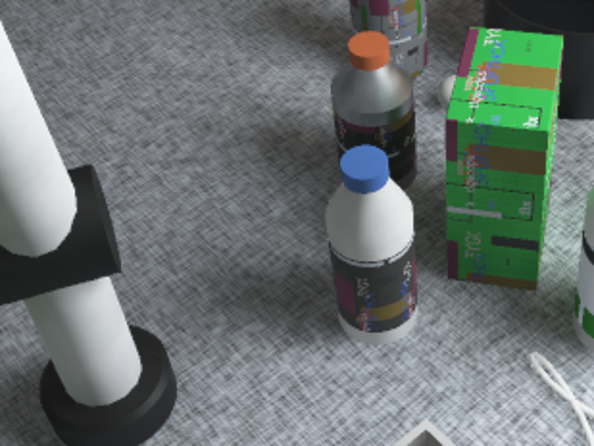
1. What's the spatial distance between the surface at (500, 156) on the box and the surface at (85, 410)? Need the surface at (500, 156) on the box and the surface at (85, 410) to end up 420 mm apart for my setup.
315 mm
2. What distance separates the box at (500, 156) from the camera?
692 mm
